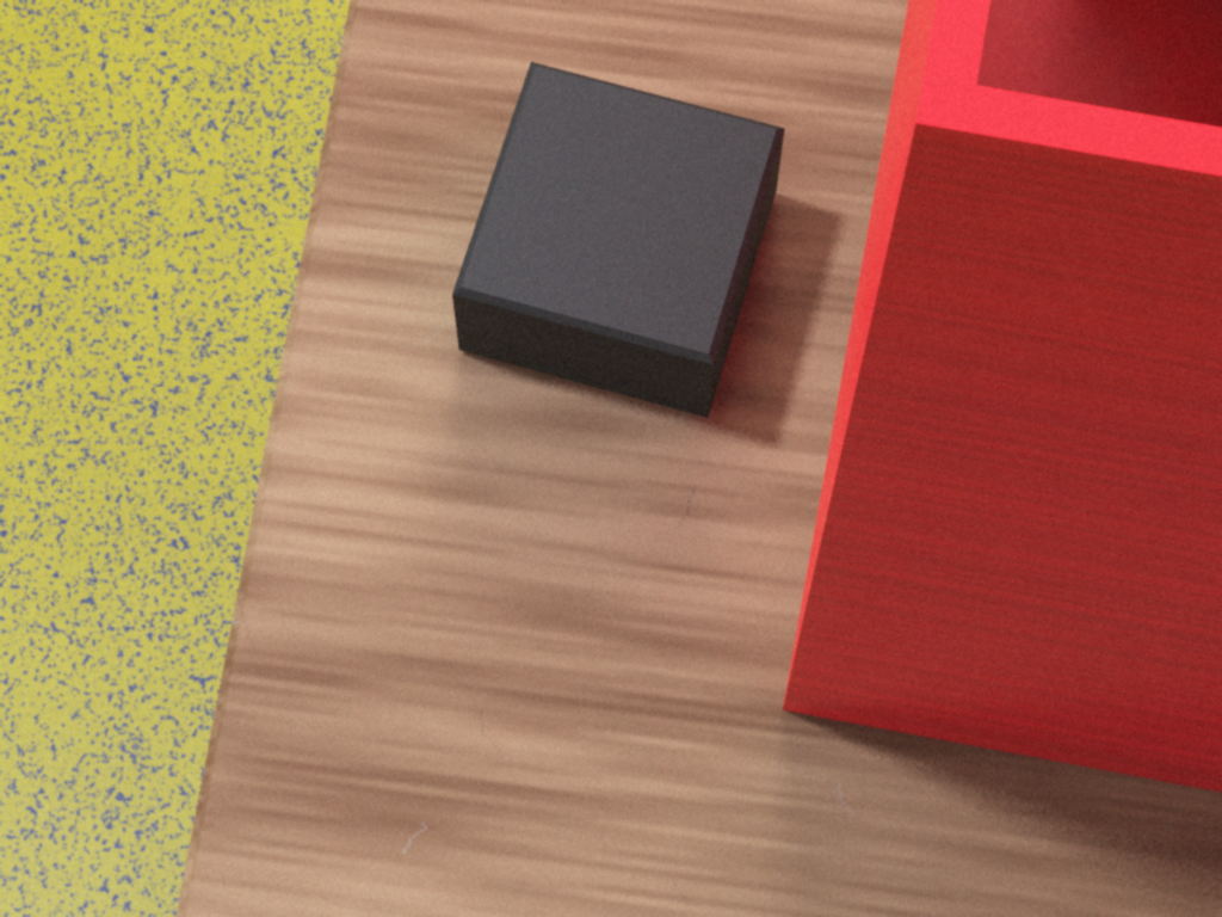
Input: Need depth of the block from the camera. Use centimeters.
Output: 48.6 cm
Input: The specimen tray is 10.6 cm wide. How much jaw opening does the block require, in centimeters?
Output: 4.8 cm
